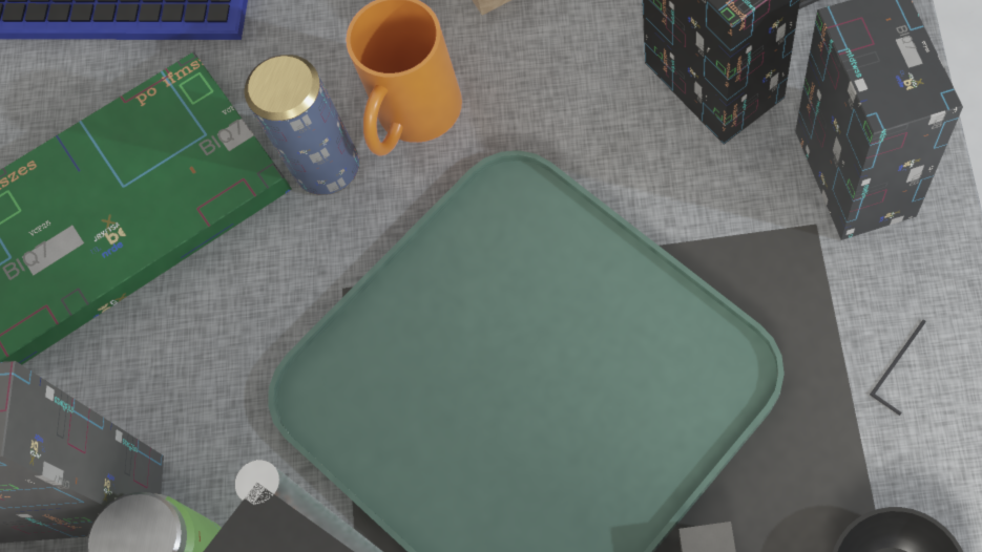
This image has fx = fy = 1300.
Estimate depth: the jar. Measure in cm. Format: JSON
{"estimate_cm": 81.8}
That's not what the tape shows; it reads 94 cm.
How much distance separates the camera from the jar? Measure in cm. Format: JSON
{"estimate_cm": 94}
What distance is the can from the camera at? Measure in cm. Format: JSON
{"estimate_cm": 105.6}
